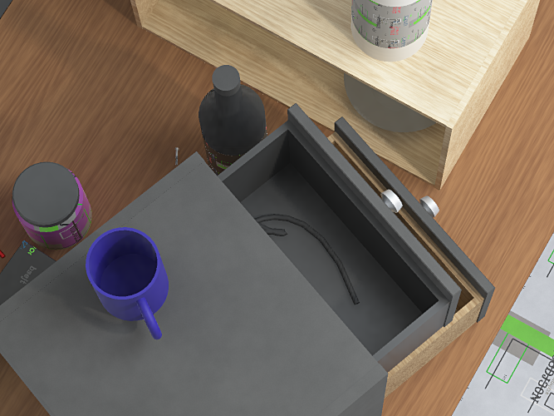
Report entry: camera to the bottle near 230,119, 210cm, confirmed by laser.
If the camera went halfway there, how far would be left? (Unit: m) 1.05 m.
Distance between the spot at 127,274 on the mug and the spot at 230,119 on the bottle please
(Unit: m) 0.28 m.
